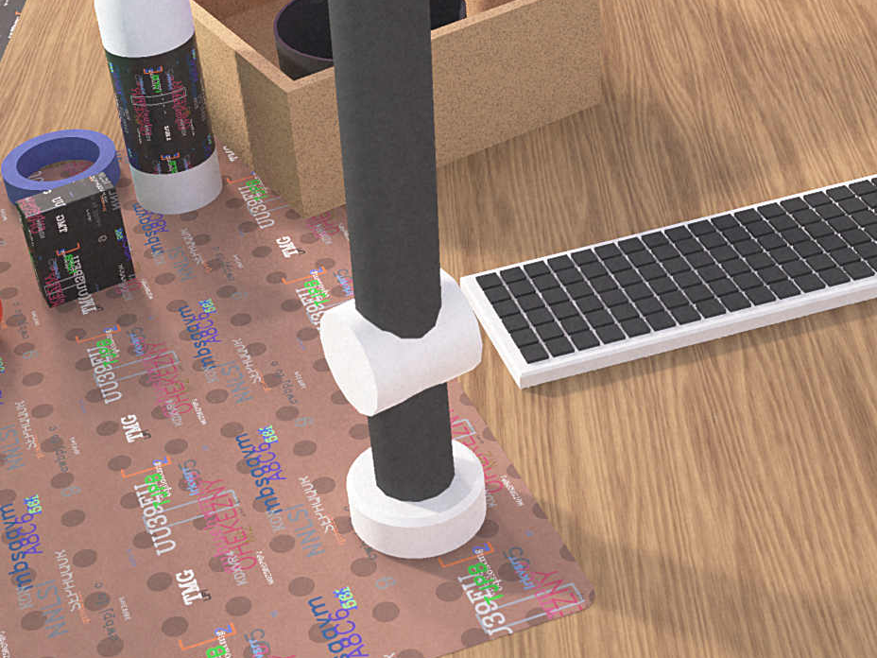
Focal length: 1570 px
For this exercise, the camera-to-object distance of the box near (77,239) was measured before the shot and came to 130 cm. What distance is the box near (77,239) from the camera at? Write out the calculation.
Distance = 130.0 cm (as stated)
There's nothing to calculate: the depth is 130.0 cm.
